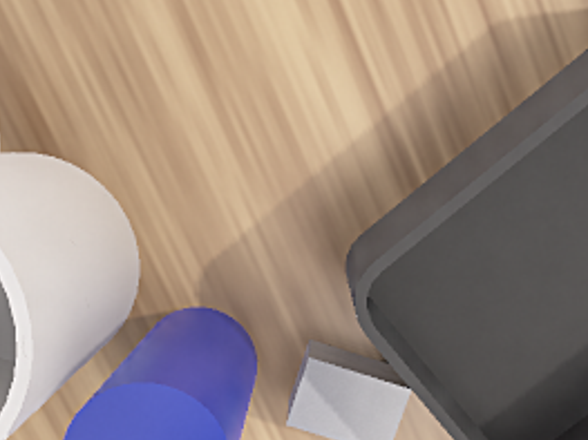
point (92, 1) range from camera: 24 centimeters.
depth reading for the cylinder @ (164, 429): 16.8 centimeters.
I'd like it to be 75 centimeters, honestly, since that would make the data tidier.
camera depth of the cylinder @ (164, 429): 16.8 centimeters.
